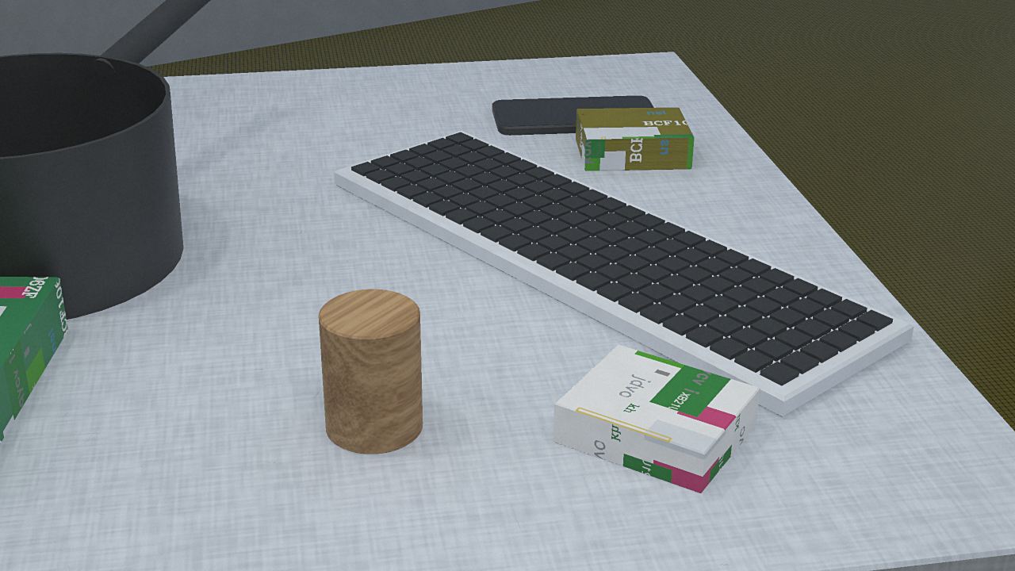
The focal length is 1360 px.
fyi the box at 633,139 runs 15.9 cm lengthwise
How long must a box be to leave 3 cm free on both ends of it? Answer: 21.9 cm.
